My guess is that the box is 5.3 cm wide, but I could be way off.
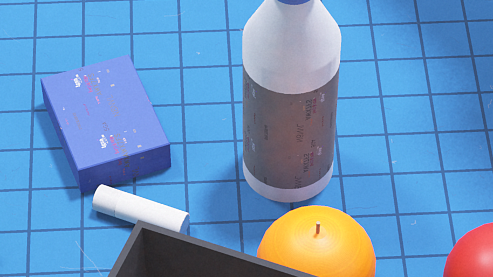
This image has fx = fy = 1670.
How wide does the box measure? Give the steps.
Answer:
Distance from the camera ≈ 116.5 cm
Endpoints: (60, 141), (151, 104)
Apparent size = sqrt((151 - 60)^2 + (141 - 104)^2) = 98 px
Physical size = distance from the camera * apparent size / focal length = 116.5 * 98 / 1670 = 6.8 cm
